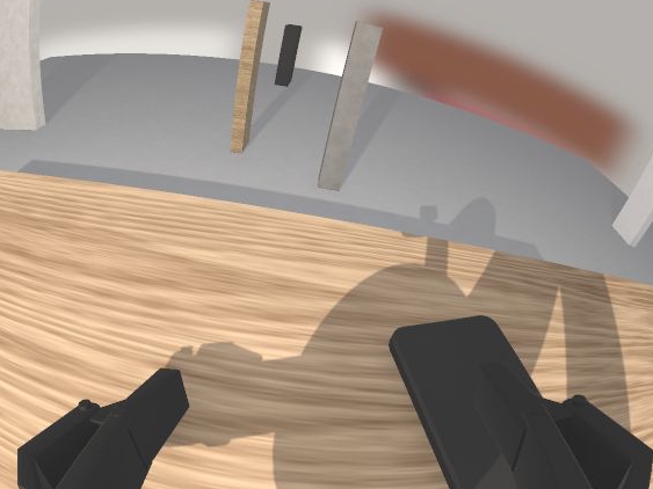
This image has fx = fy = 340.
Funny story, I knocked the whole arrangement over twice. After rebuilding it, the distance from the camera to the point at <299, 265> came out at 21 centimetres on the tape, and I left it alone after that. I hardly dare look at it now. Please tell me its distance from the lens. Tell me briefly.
From what you told me, 21 centimetres.
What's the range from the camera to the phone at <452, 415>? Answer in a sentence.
The depth is 13.6 centimetres.
